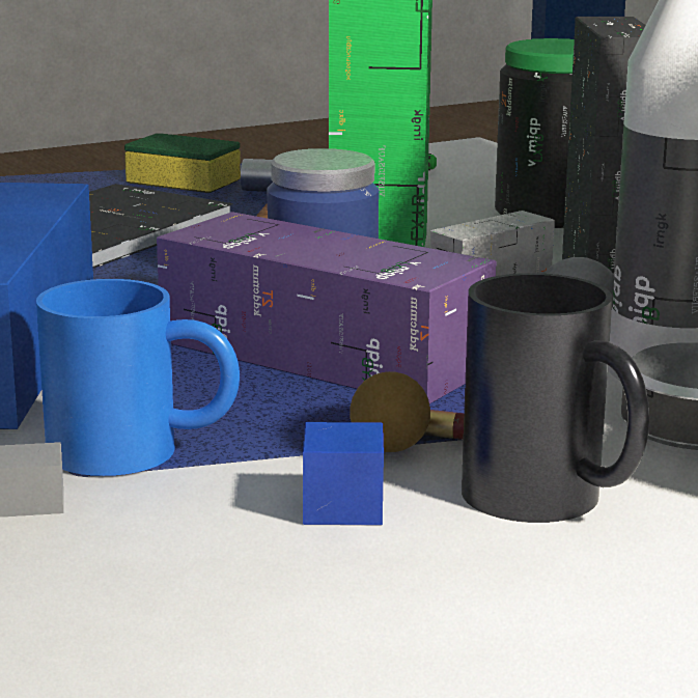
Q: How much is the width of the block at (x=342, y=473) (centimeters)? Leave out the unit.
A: 3.8
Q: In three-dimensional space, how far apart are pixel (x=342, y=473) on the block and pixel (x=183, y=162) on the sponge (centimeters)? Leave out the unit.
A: 67.8
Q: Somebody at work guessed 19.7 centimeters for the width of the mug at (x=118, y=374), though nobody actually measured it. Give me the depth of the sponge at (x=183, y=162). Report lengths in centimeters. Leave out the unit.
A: 141.4
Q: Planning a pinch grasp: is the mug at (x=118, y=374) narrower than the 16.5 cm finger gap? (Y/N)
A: Y.
